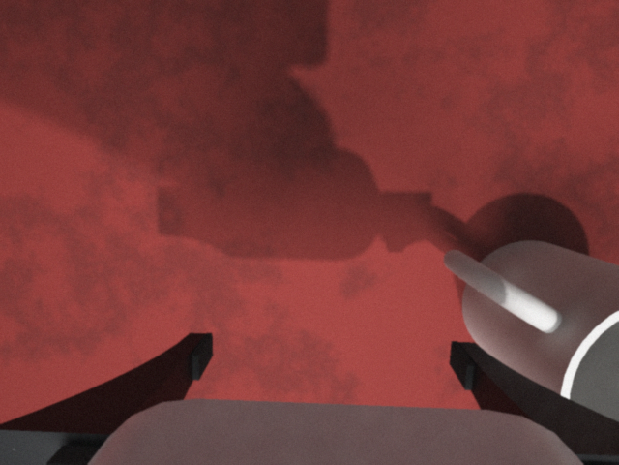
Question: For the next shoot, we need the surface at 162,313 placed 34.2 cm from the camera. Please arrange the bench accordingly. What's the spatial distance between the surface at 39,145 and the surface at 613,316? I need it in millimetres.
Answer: 287 mm

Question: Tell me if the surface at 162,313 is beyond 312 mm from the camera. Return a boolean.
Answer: False

